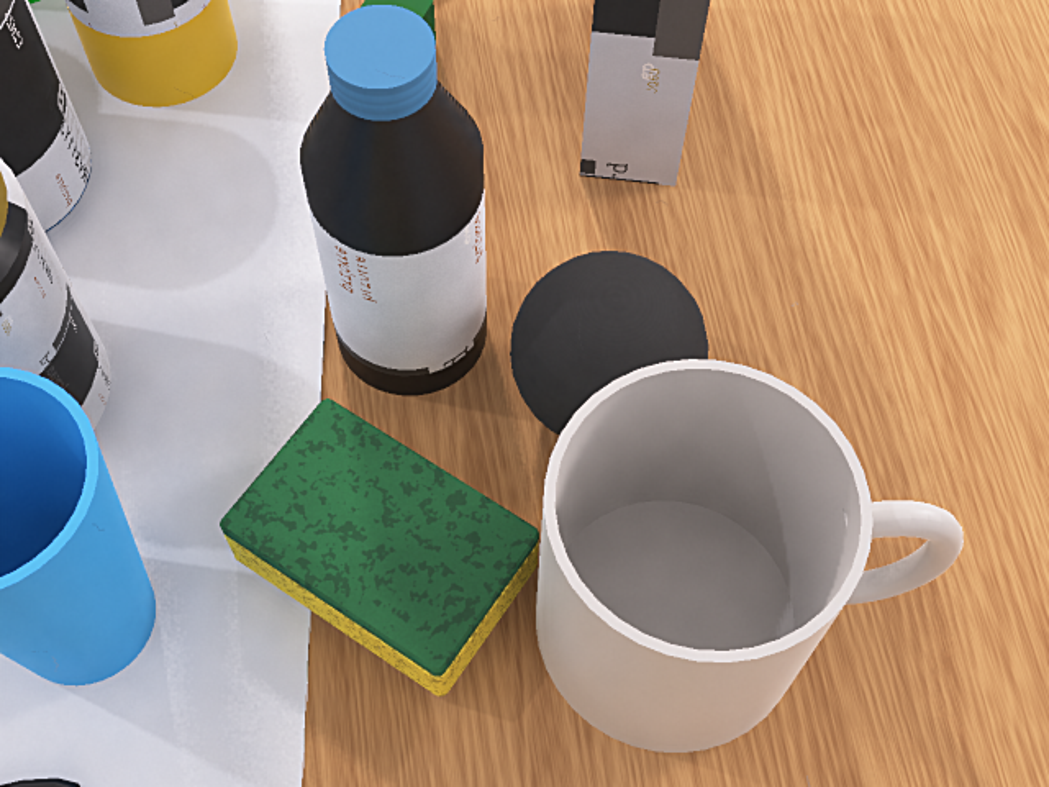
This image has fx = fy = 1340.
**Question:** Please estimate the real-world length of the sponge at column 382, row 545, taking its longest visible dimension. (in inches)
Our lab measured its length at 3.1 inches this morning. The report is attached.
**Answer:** 3.1

